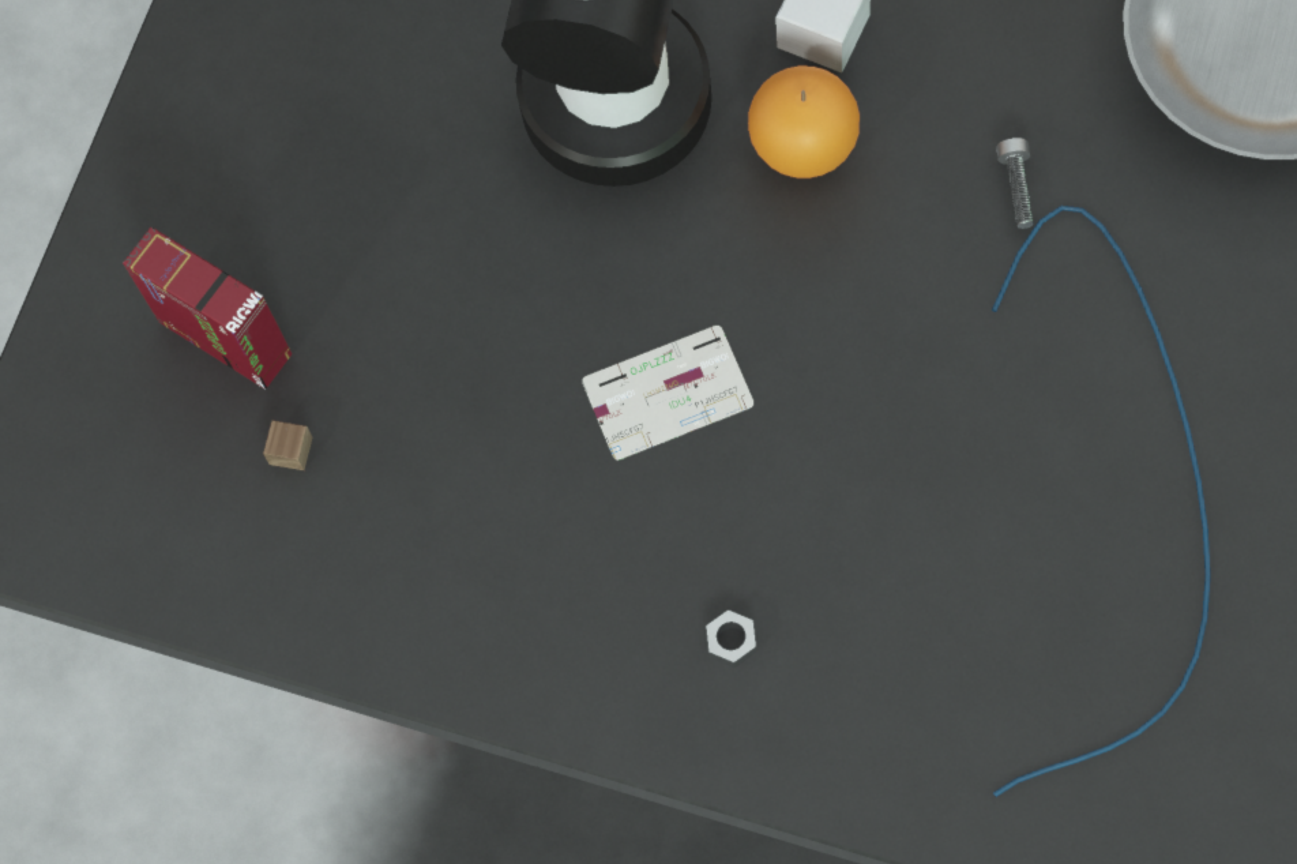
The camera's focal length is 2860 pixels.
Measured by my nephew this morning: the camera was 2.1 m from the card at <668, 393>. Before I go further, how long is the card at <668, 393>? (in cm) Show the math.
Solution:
Depth ≈ 210.0 cm (from the question)
Edge pixels: (598, 419), (736, 365)
Size in the image = sqrt((736 - 598)^2 + (419 - 365)^2) = 148 px
Actual size = depth * size in the image / focal length = 210.0 * 148 / 2860 = 10.9 cm
